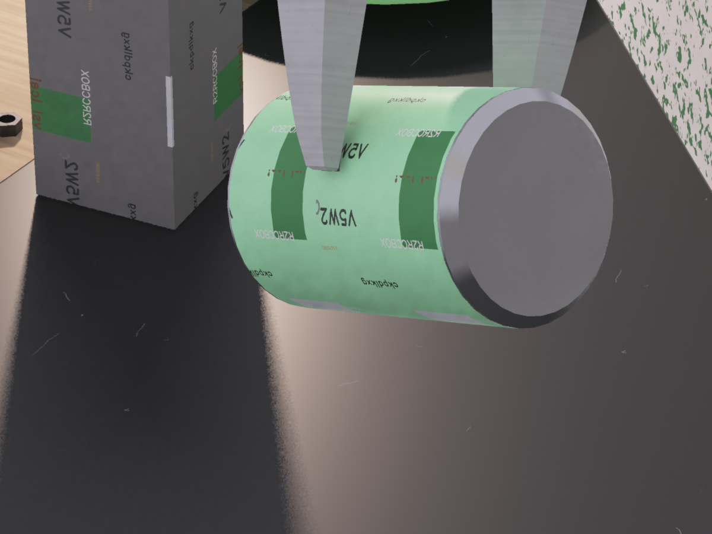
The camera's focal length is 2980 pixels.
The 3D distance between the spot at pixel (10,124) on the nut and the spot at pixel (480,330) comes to 28.3 cm.
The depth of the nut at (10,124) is 147.6 cm.
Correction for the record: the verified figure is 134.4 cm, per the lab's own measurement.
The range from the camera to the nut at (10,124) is 134.4 cm.
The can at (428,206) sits 81.4 cm from the camera.
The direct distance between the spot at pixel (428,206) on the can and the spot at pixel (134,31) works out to 44.4 cm.
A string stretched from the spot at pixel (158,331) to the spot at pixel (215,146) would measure 11.6 cm.
